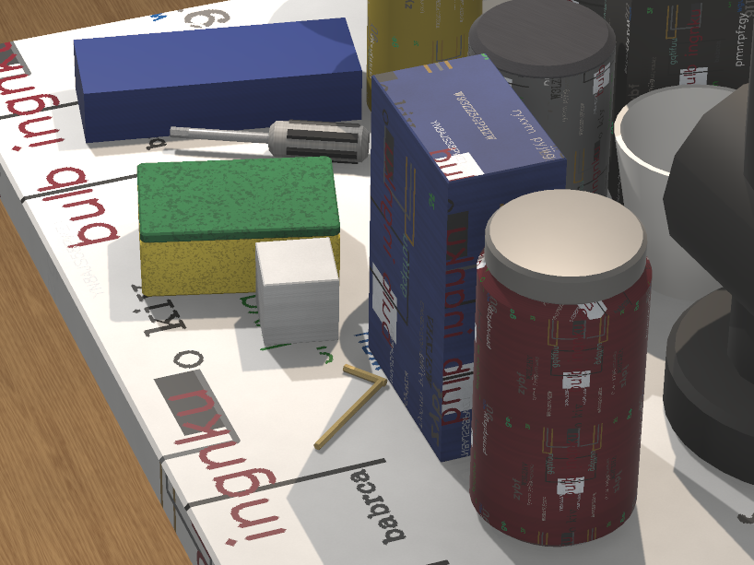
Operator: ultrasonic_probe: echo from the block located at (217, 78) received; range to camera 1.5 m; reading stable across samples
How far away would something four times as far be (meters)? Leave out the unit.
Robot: 6
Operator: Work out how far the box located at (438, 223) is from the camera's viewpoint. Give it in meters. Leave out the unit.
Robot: 1.27
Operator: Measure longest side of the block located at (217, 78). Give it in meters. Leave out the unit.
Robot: 0.12
